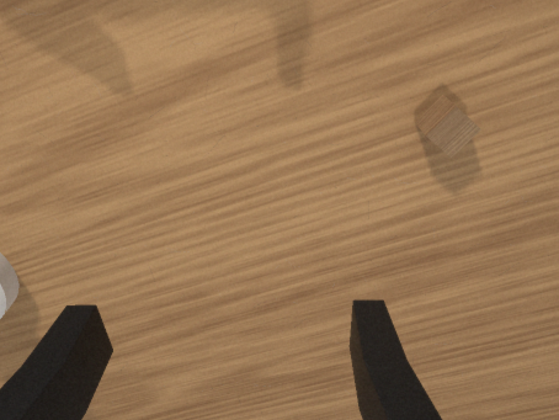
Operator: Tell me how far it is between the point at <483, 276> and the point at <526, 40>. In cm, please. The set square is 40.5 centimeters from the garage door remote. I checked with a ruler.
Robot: That's roughly 17.7 centimeters.
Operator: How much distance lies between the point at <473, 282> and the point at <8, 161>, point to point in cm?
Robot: My estimate is 34.8 centimeters.
